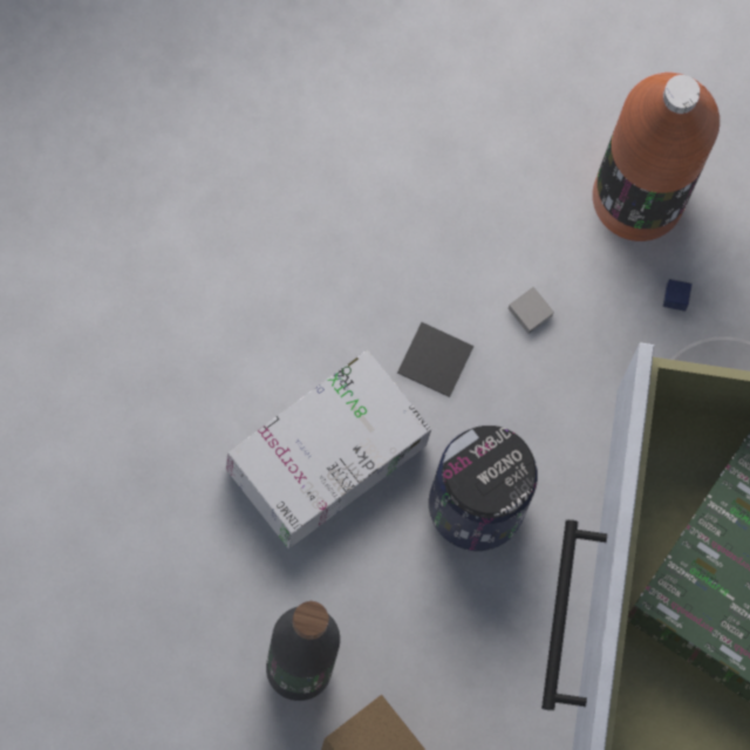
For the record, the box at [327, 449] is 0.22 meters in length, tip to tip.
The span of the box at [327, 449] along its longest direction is 0.22 meters.
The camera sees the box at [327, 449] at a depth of 4.97 meters.
